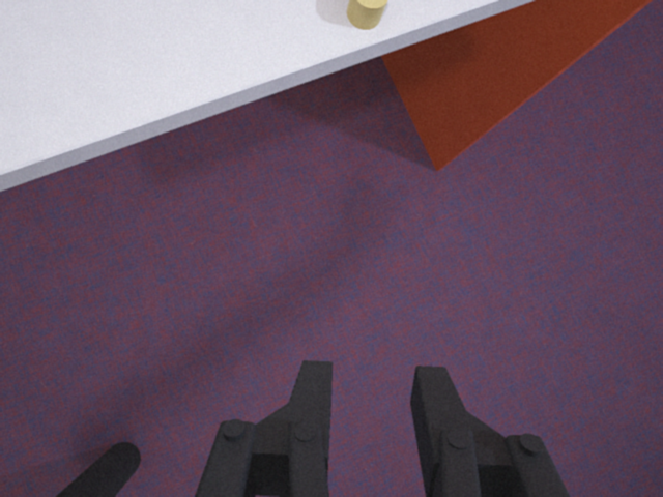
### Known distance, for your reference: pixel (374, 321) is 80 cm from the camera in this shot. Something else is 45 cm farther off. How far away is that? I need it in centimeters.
125 cm

